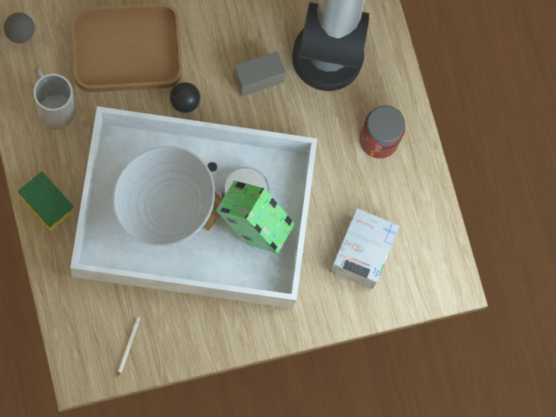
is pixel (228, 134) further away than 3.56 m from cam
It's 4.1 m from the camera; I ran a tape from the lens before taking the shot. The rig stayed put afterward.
yep
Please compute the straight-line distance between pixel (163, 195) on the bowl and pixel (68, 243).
0.26 m
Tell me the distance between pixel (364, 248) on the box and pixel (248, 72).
I get 0.52 m.
